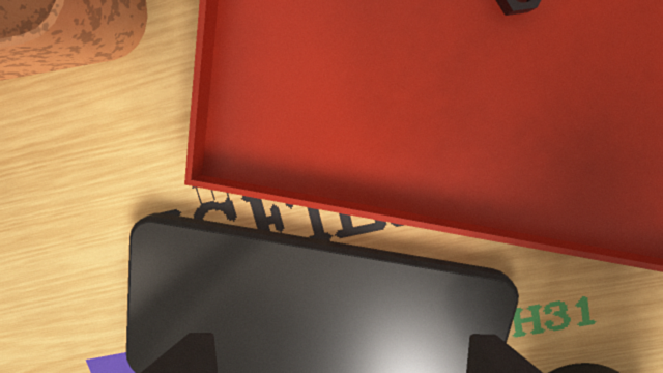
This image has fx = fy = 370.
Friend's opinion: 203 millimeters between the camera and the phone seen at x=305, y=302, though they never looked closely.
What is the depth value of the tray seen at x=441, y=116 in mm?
132 millimeters.
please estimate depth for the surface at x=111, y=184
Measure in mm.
149 millimeters.
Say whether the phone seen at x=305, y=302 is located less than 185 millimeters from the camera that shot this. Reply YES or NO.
YES.
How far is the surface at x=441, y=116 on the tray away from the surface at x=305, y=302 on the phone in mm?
87 millimeters.
